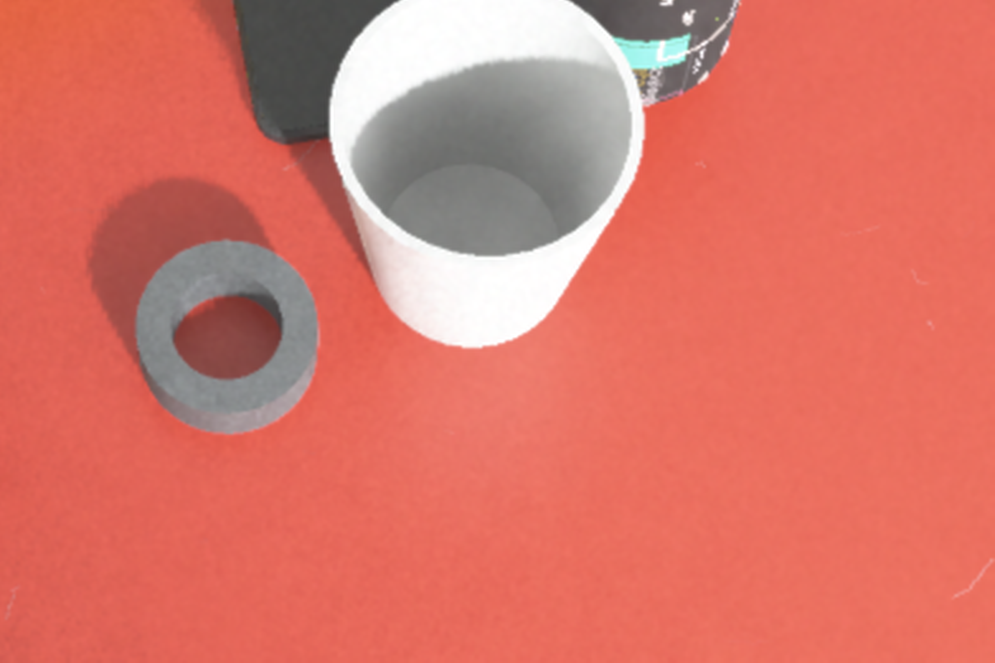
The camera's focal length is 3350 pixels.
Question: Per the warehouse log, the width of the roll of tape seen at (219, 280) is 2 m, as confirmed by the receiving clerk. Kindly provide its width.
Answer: It looks closer to 2 inches, so I'd double-check that 2 m.

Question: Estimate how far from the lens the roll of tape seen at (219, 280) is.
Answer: Around 37.8 inches

